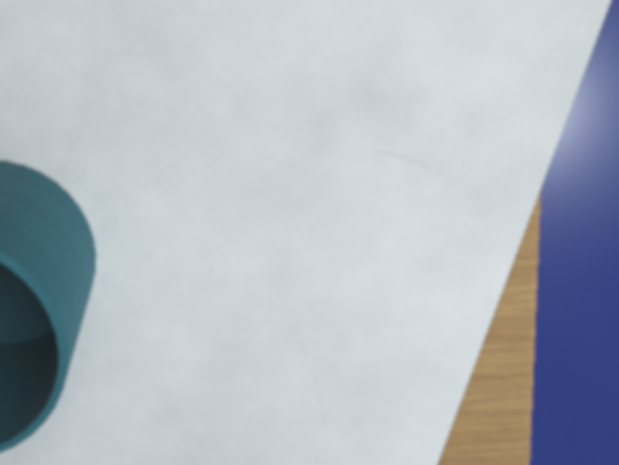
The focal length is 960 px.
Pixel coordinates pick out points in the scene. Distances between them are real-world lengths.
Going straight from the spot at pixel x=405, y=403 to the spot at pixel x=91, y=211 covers 16 centimeters.
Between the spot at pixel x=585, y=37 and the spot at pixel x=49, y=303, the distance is 23 centimeters.
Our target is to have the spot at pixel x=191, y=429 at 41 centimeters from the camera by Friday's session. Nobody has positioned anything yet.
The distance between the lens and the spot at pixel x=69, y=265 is 34 centimeters.
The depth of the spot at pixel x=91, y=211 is 39 centimeters.
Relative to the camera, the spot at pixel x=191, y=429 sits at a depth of 43 centimeters.
